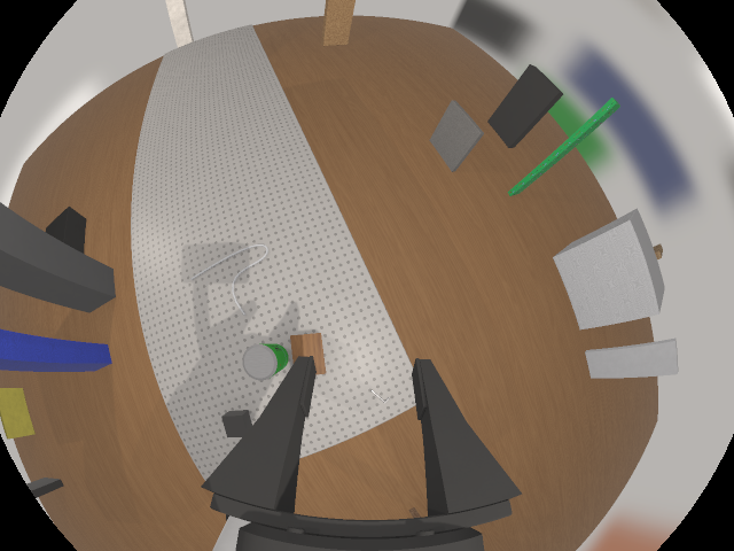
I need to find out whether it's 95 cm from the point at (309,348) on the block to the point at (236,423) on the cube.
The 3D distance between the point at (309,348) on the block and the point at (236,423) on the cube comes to 20.4 cm.
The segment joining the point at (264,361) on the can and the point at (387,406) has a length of 27.1 cm.
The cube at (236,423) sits 35.3 cm from the camera.
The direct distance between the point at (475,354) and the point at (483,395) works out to 28.4 cm.
